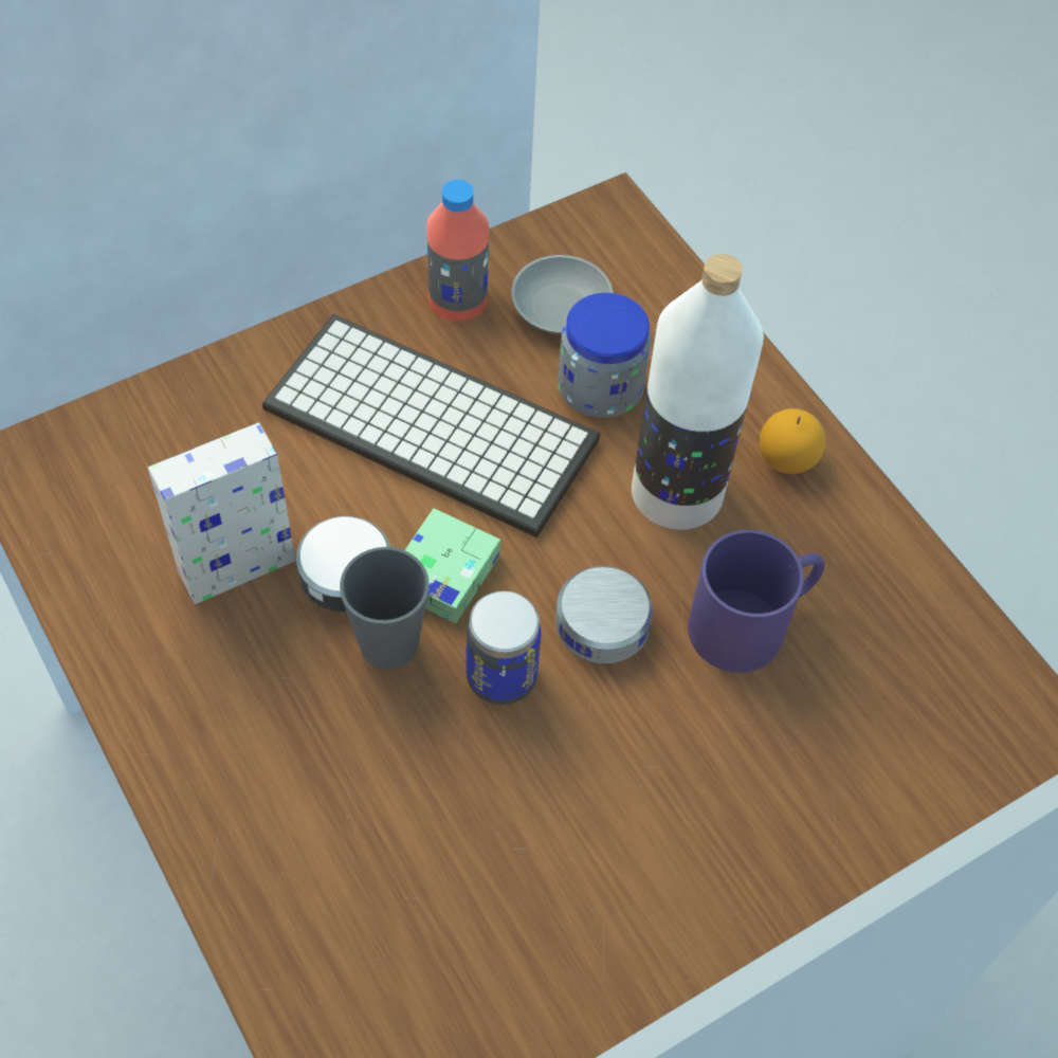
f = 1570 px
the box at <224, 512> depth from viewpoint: 4.3 feet
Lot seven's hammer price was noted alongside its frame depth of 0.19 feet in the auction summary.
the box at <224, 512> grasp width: 0.3 feet
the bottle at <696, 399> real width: 0.3 feet
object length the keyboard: 1 foot
